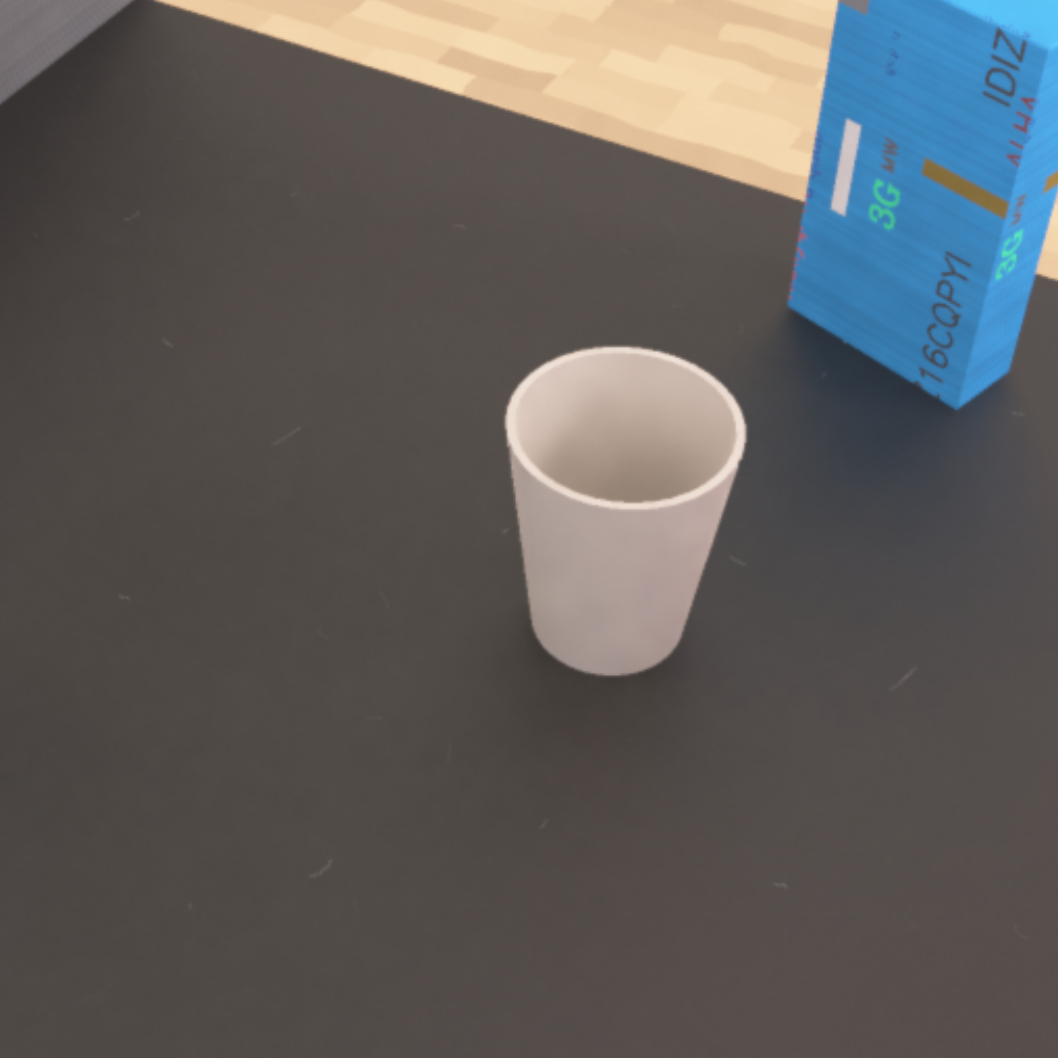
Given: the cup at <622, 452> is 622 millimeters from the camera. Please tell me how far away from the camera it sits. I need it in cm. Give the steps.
Distance ≈ 62.2 cm (given)
So the depth is 62.2 cm.
